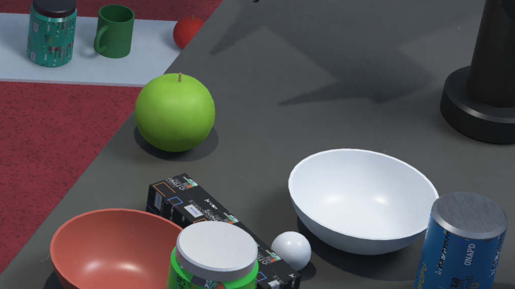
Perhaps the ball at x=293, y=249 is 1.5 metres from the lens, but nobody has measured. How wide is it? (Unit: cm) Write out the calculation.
Depth ≈ 213.5 cm
Endpoints: (279, 235), (308, 261)
Apparent size = √((308 − 279)² + (261 − 235)²) = 39 px
Focal length ≈ 2190 px
Actual size = depth × apparent size ÷ focal length = 213.5 × 39 ÷ 2190 = 3.8 cm
